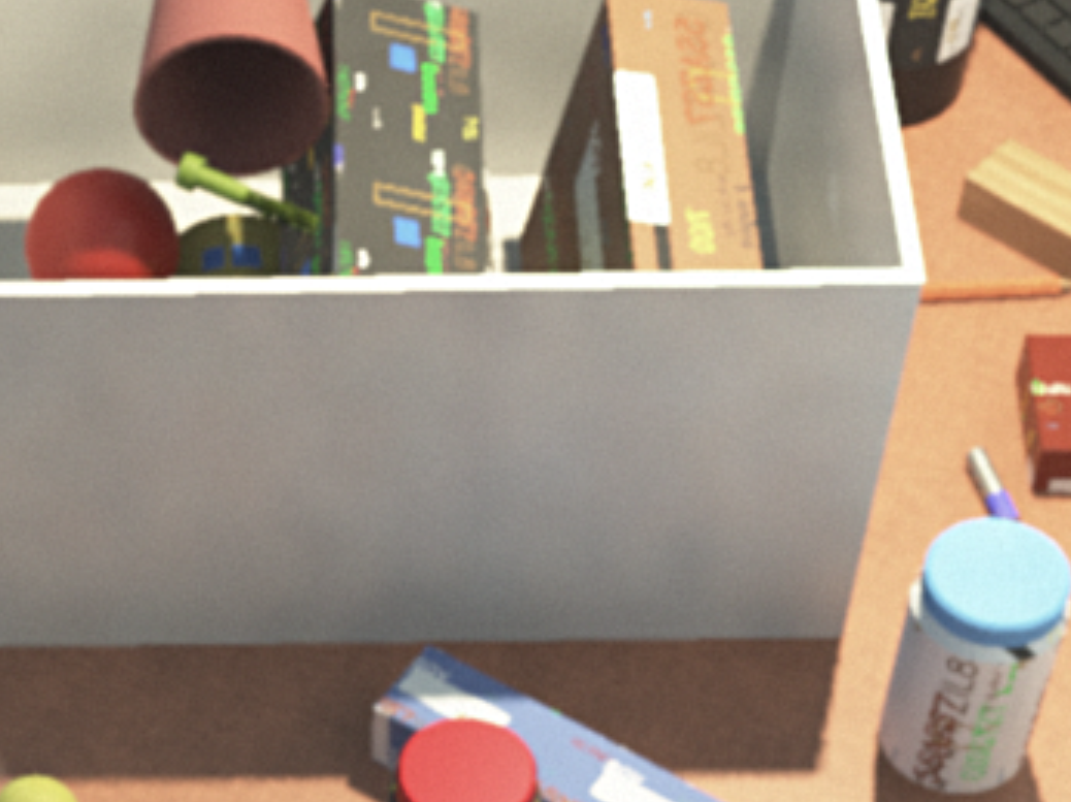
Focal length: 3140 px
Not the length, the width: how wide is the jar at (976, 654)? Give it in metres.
0.06 m
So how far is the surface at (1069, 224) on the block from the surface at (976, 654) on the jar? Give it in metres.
0.34 m
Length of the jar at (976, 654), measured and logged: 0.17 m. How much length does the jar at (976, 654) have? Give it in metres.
0.17 m
